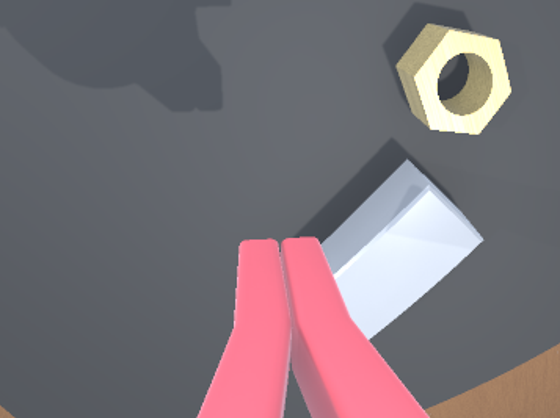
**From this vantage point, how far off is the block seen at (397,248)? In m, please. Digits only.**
0.181

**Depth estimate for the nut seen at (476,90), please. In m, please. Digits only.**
0.168

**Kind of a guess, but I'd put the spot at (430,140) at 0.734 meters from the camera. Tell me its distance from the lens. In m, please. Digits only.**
0.188

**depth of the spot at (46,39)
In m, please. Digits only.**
0.15

